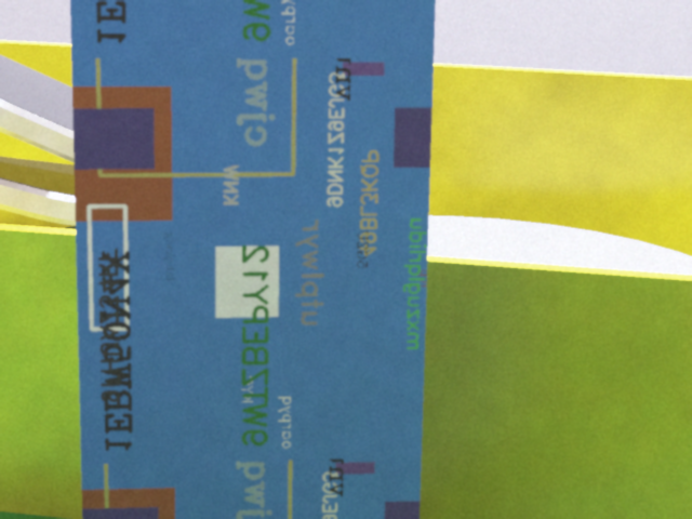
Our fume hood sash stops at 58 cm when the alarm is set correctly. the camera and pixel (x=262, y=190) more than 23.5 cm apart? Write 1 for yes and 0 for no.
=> 1
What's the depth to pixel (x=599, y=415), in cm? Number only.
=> 43.4
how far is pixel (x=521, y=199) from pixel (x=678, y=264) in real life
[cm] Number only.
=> 8.6
